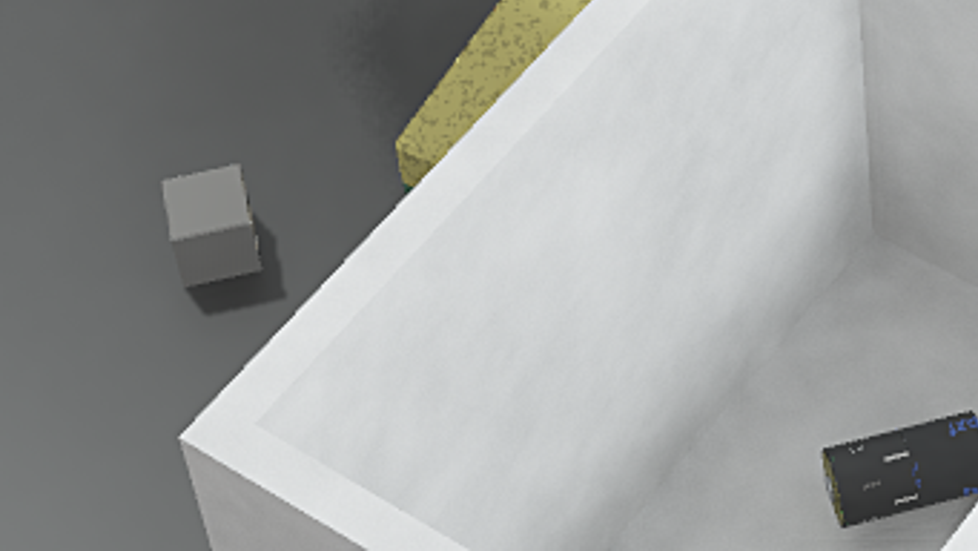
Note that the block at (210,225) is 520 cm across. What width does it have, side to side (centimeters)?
About 3 cm, going by the photo. Is 520 cm a typo?
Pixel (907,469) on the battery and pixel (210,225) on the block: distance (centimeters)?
26 cm
